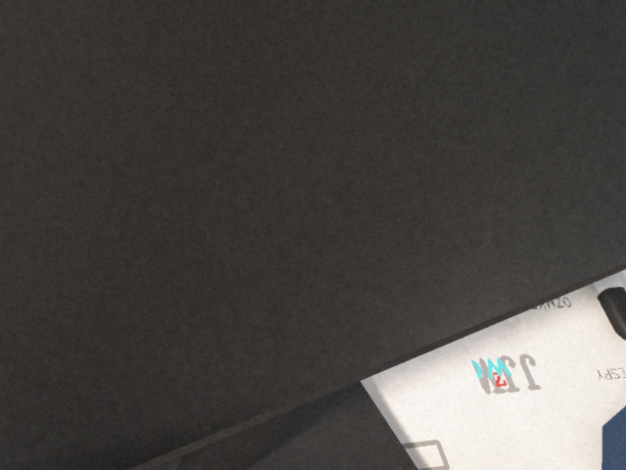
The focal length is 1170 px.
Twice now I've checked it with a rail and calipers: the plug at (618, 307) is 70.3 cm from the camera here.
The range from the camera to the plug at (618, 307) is 70.3 cm.
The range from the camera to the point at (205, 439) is 43.9 cm.
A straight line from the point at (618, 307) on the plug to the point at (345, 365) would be 29.7 cm long.
